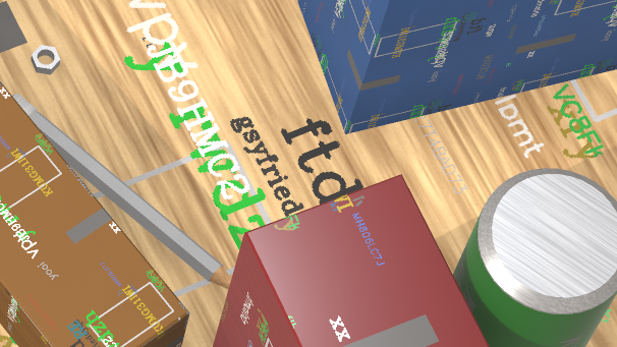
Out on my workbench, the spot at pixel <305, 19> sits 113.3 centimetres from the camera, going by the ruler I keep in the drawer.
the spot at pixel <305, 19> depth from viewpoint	113.3 centimetres.
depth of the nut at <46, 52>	111.3 centimetres.
